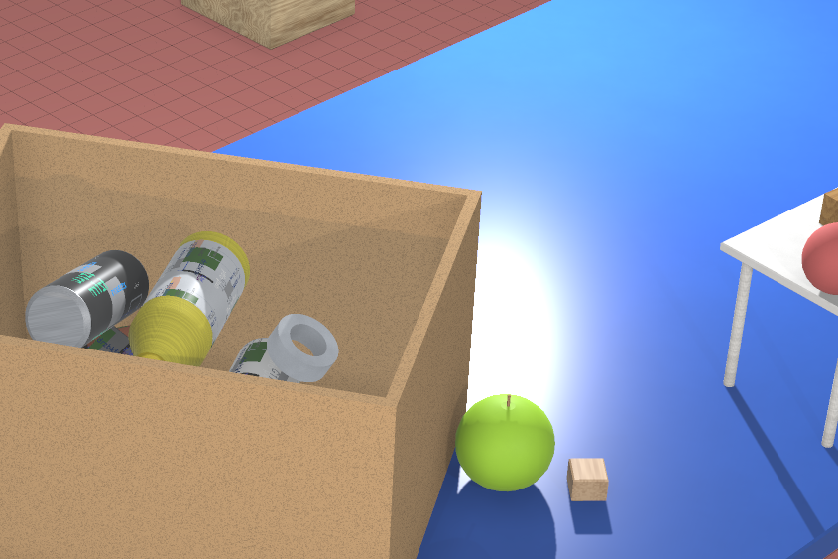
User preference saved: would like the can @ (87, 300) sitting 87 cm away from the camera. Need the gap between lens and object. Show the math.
True size ≈ 5.1 cm
Edge pixels: (69, 272), (104, 331)
Size in the image = √((104 - 69)² + (331 - 272)²) = 69 px
Focal length ≈ 2230 px
Depth = focal length · true size / size in the image = 2230 · 5.1 / 69 = 164.8 cm
